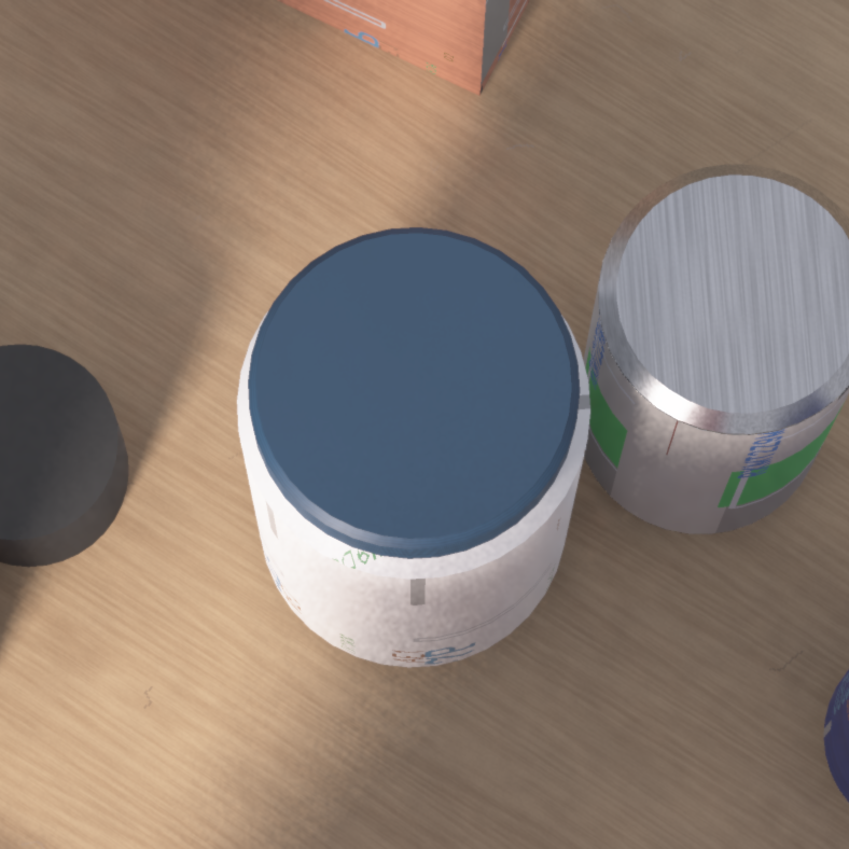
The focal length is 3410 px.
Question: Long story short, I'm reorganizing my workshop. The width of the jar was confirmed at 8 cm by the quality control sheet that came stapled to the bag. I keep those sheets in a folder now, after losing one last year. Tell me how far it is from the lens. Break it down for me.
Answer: Physical size ≈ 8.0 cm (your figure)
Edge pixels: (248, 480), (589, 410)
Size in pixels = √((589 − 248)² + (480 − 410)²) = 348 px
Distance = focal length × physical size ÷ size in pixels = 3410 × 8.0 ÷ 348 = 78.4 cm
